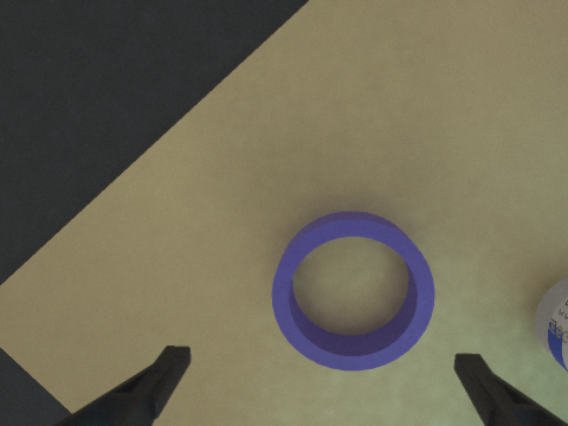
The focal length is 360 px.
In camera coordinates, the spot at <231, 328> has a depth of 25 cm.
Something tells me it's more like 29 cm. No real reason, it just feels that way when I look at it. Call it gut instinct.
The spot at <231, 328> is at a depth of 25 cm.
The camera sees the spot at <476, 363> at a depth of 13 cm.
